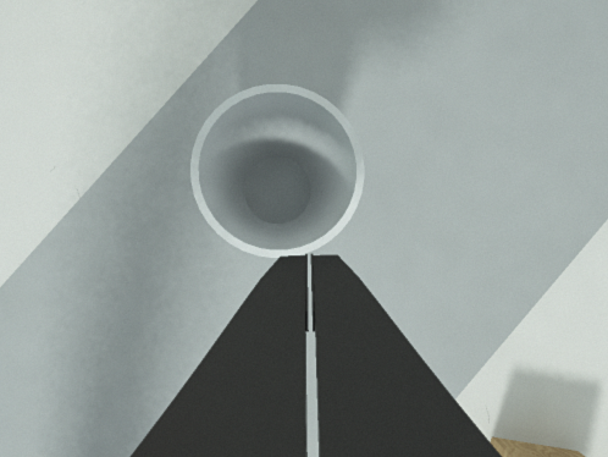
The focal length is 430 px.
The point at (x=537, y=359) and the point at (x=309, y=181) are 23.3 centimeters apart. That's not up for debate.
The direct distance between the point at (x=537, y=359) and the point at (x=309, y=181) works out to 23.3 centimeters.
